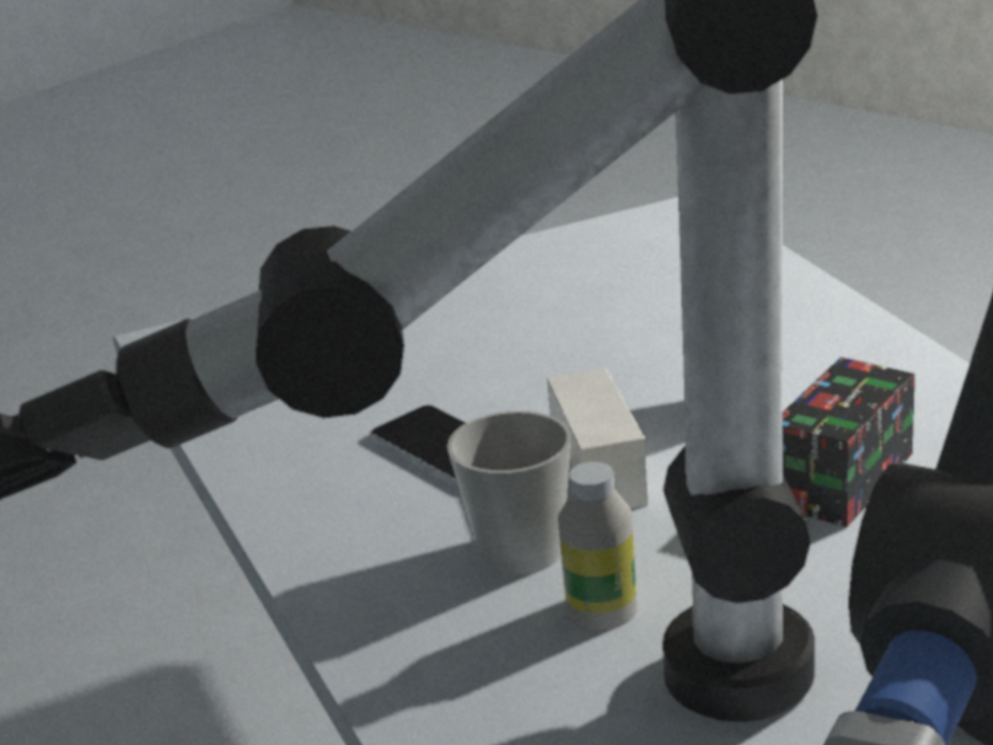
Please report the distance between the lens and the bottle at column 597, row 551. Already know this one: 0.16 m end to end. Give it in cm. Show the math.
Actual span = 16.0 cm (as stated)
Endpoints: (590, 462), (602, 628)
Span in pixels = sqrt((602 - 590)^2 + (628 - 462)^2) = 166 px
Focal length ≈ 1700 px
Distance from the camera = focal length * actual span / span in pixels = 1700 * 16.0 / 166 = 163.9 cm
